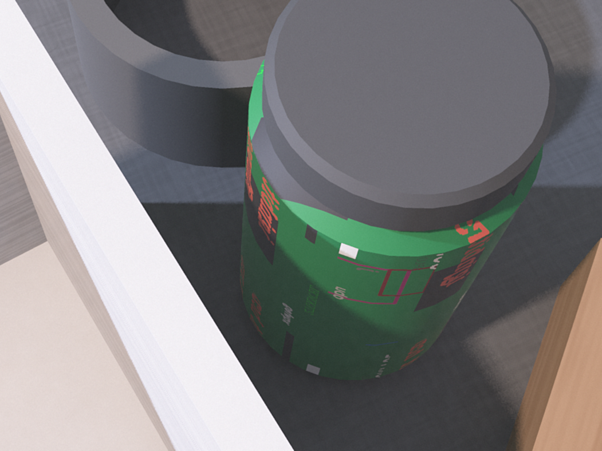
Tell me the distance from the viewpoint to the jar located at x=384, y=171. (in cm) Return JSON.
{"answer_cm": 20.2}
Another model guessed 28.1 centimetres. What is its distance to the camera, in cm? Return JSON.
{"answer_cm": 20.2}
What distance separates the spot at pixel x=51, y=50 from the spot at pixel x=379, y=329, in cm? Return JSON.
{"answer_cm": 15.7}
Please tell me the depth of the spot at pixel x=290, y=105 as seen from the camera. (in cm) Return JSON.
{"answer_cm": 20.7}
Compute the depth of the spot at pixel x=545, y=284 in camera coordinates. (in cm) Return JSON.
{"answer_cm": 32.6}
